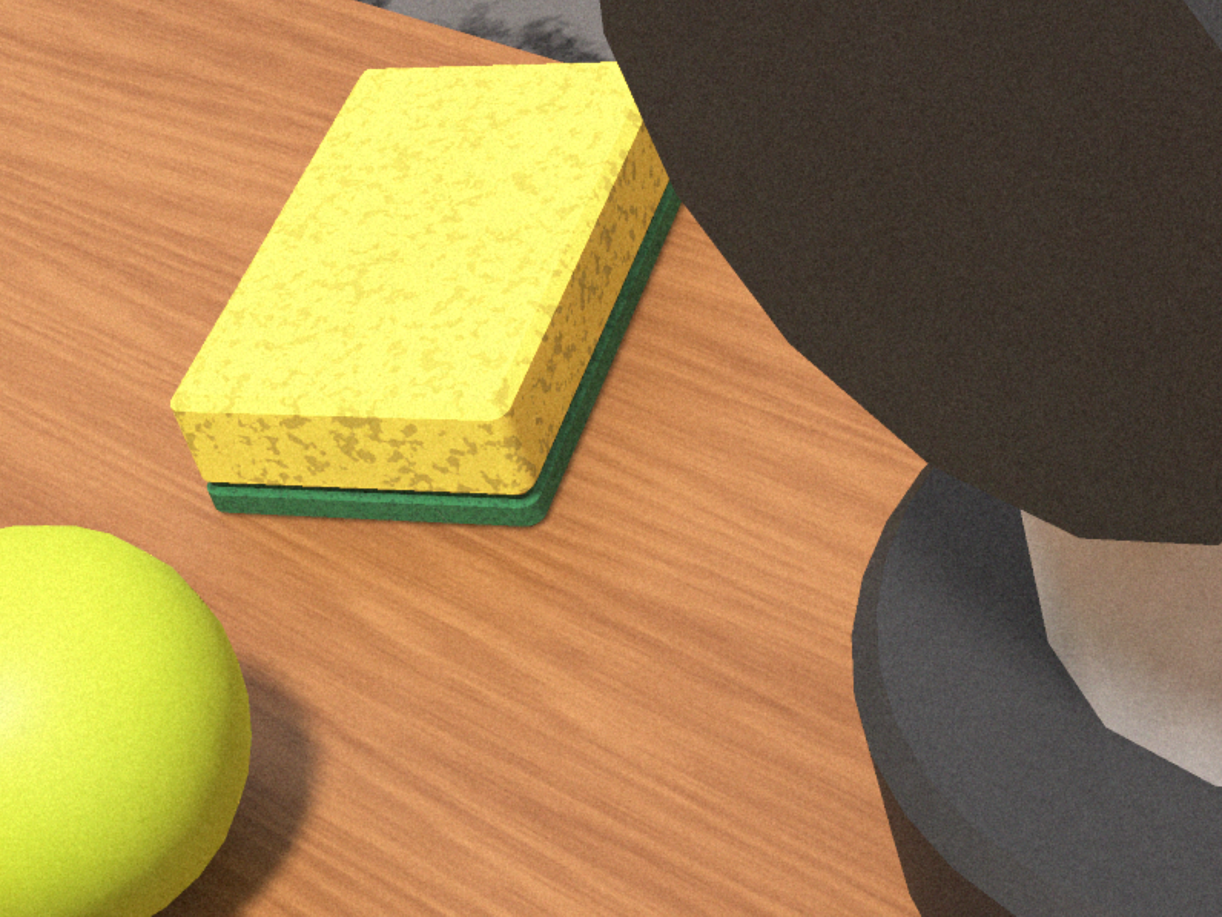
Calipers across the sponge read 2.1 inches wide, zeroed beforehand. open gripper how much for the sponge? 2.1 inches.
